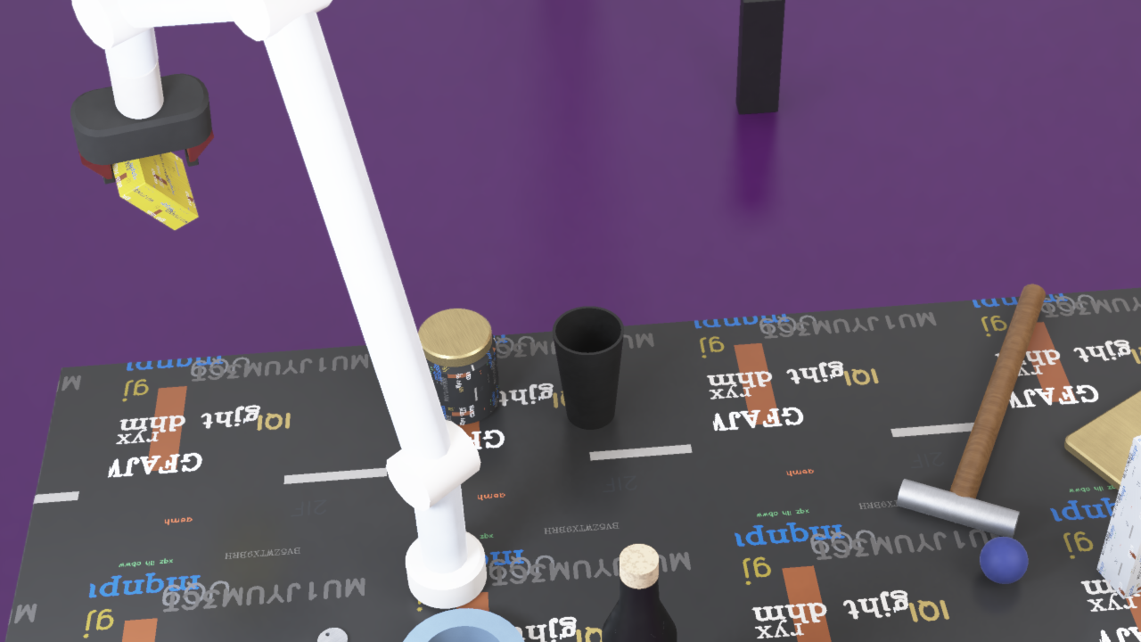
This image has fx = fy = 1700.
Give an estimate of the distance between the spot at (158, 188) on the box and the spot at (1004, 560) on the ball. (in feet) 2.7 ft
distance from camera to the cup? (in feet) 5.4 ft
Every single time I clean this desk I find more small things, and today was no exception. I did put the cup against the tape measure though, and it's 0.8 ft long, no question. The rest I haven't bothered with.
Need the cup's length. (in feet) 0.8 ft
